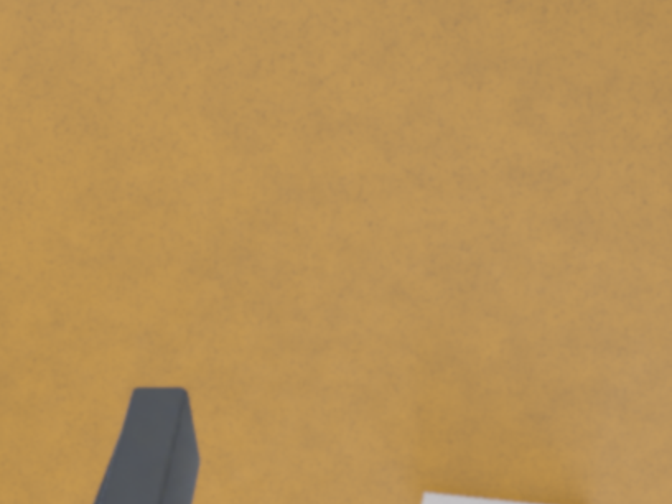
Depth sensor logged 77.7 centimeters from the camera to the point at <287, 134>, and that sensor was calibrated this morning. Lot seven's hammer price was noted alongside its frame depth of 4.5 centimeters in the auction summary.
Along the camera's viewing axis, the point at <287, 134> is 77.7 centimeters out.
